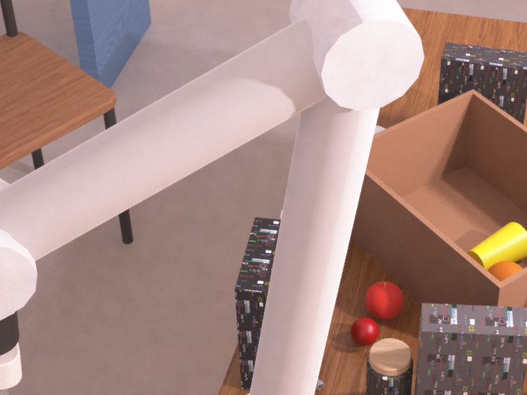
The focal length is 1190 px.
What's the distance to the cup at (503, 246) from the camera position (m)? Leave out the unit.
1.98
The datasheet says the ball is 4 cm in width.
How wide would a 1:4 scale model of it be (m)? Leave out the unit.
0.01
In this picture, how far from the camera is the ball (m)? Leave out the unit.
1.7
